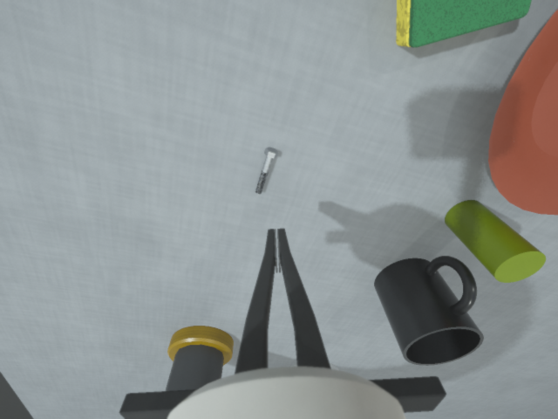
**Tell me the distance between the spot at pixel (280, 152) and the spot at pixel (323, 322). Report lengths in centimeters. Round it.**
26

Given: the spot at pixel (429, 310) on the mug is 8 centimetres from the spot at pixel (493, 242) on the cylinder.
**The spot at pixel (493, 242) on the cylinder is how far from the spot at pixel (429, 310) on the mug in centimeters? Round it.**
8

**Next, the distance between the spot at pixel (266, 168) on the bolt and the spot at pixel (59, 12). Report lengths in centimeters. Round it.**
15

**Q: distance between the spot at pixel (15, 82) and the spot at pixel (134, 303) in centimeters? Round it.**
24

